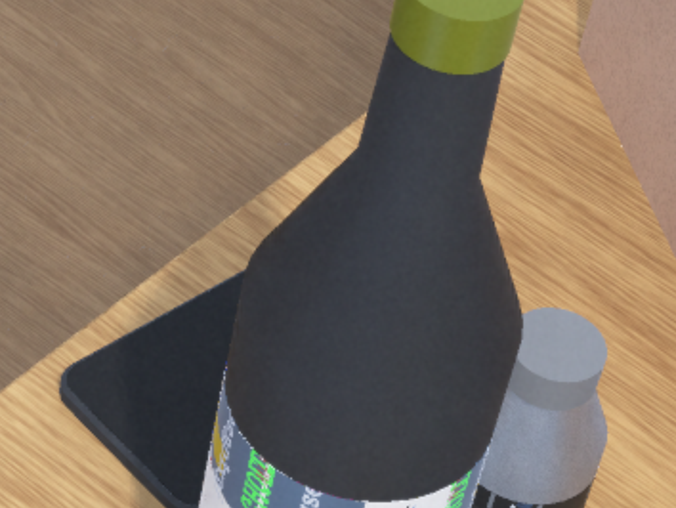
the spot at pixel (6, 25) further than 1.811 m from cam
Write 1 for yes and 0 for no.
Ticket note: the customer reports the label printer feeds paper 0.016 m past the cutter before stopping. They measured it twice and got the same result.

1

